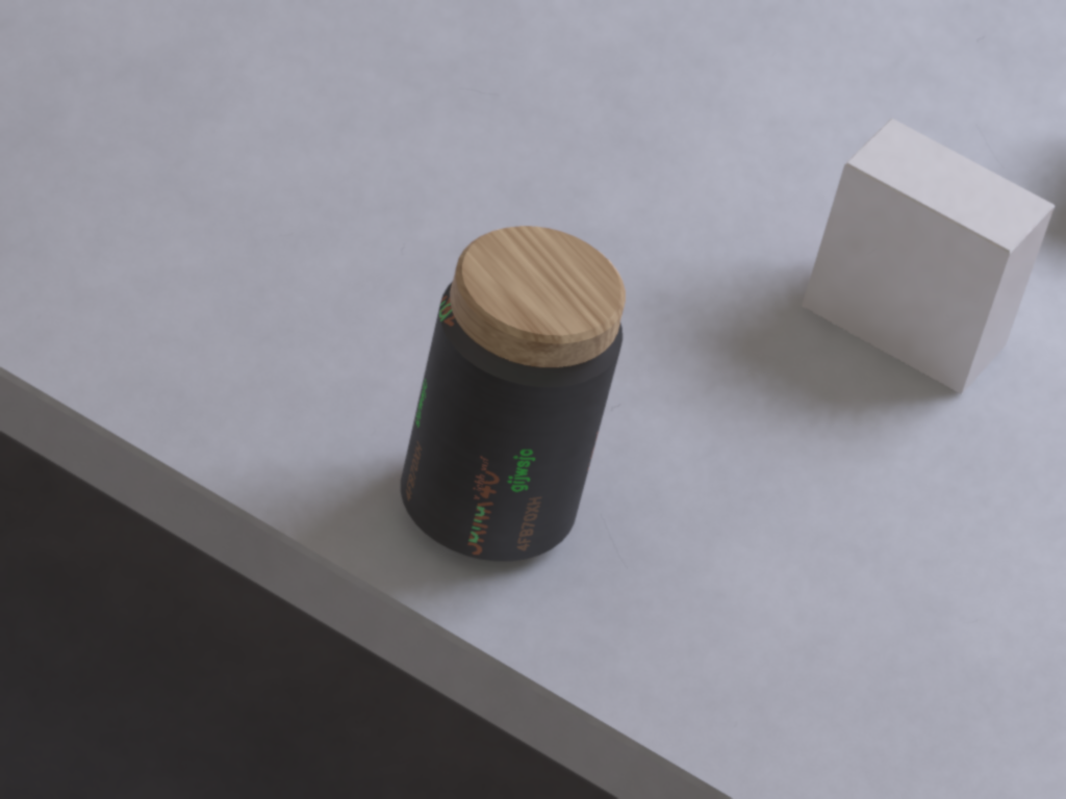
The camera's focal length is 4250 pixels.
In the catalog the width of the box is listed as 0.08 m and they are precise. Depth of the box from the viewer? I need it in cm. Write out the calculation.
Real span = 8.0 cm, as given
Opposite edges: (832, 205), (1018, 305)
Apparent span = √((1018 − 832)² + (305 − 205)²) = 211 px
Distance = focal length × real span / apparent span = 4250 × 8.0 / 211 = 161.1 cm
